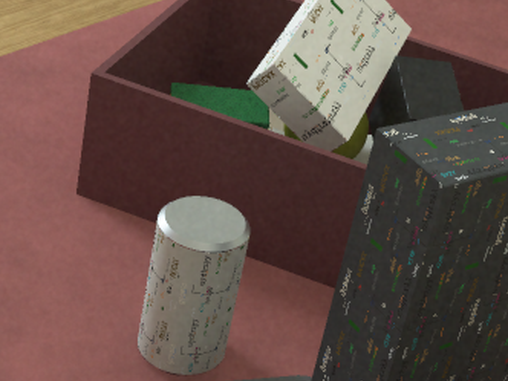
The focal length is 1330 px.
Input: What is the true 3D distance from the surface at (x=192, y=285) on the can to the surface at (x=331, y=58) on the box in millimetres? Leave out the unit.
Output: 280
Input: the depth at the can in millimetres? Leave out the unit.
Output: 933
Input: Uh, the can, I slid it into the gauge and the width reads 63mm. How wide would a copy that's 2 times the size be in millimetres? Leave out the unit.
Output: 126
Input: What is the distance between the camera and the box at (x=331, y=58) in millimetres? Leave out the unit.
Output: 1128
